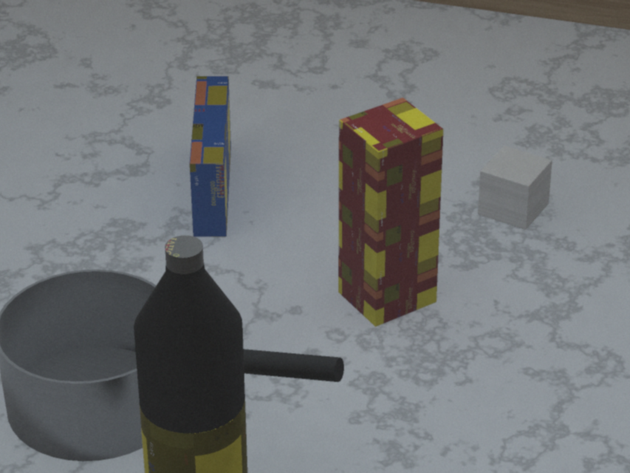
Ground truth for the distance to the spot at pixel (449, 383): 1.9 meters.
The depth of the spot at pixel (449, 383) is 1.9 meters.
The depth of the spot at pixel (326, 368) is 1.73 meters.
